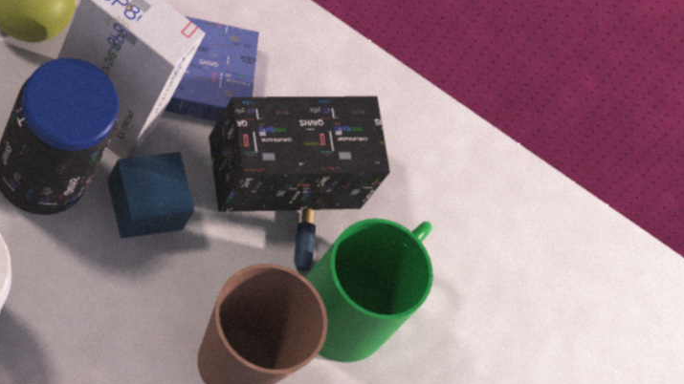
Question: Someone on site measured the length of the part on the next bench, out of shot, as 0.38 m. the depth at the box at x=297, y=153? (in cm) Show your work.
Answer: Physical span ≈ 13.9 cm
Opposite edges: (211, 154), (386, 151)
Span in pixels = √((386 - 211)² + (154 - 151)²) = 175 px
Focal length ≈ 2110 px
Distance from the camera = focal length × physical span / span in pixels = 2110 × 13.9 / 175 = 167.6 cm
